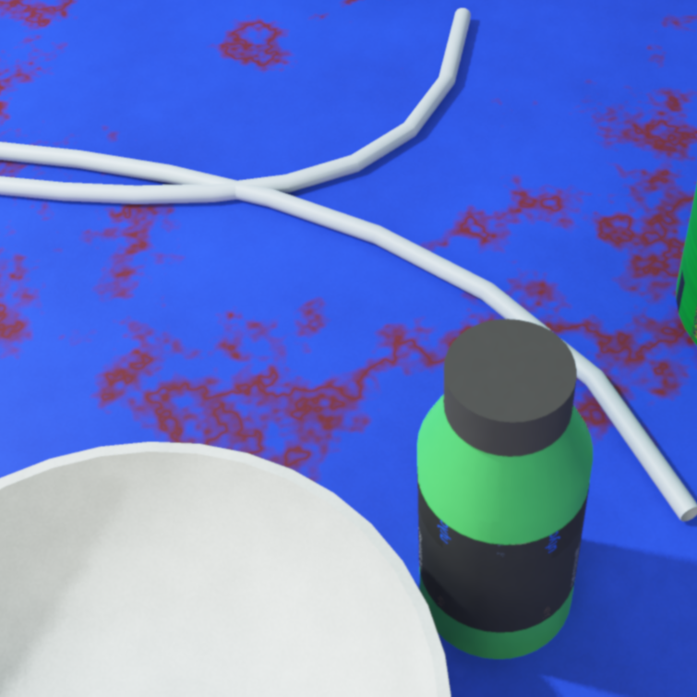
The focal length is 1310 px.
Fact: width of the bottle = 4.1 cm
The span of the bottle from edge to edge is 4.1 cm.
